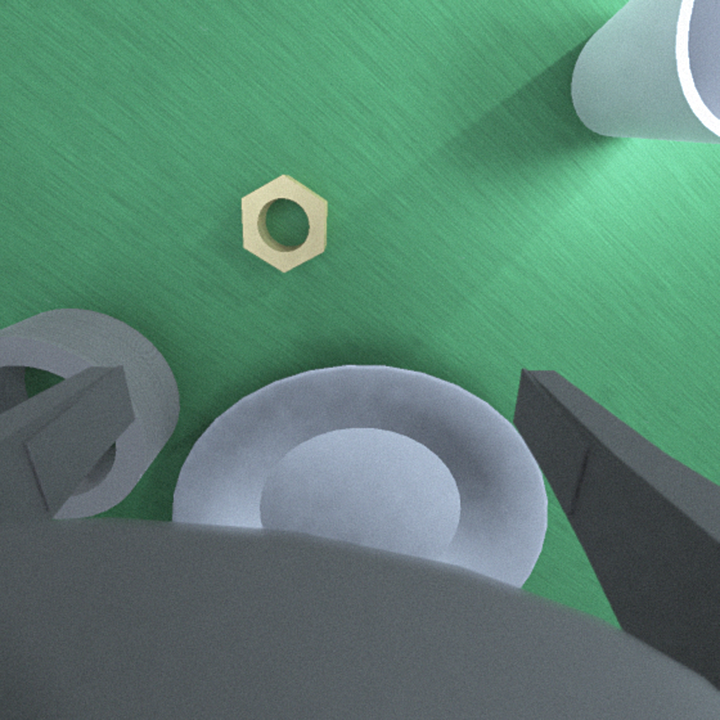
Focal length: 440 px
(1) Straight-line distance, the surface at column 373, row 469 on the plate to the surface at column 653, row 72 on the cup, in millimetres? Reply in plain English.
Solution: Measured in 3D, the distance from the surface at column 373, row 469 on the plate to the surface at column 653, row 72 on the cup is 230 millimeters.
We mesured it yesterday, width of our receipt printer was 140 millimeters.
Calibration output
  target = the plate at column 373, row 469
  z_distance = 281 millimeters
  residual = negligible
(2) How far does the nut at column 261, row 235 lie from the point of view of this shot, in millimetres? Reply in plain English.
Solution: Measured from the camera, the nut at column 261, row 235 is 213 millimeters away.
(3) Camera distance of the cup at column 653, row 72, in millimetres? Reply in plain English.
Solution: The range from the camera to the cup at column 653, row 72 is 140 millimeters.
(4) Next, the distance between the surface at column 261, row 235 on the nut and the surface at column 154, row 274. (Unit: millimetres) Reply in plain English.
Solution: The surface at column 261, row 235 on the nut and the surface at column 154, row 274 are 69 millimeters apart.
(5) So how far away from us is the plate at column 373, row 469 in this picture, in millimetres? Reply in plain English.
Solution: The plate at column 373, row 469 is at a depth of 281 millimeters.
